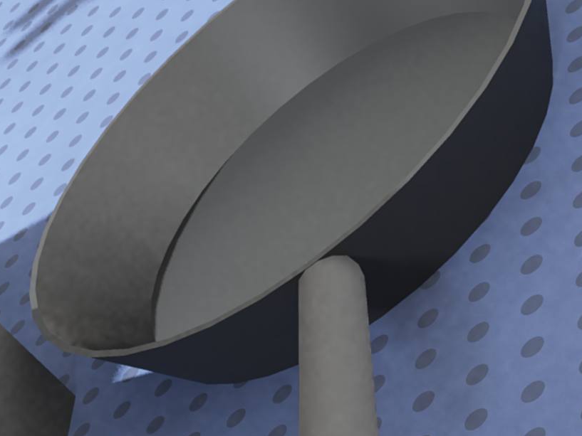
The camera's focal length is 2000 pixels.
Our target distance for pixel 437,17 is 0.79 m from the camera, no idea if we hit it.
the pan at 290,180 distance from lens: 0.795 m
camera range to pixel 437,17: 0.813 m
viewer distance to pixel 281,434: 0.673 m
